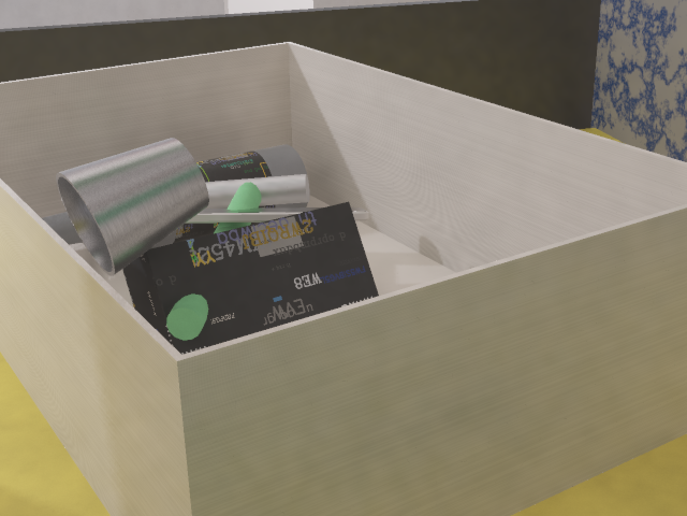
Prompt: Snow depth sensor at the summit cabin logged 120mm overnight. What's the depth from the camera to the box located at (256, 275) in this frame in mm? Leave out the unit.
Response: 718

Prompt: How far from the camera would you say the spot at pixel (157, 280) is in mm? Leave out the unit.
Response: 683

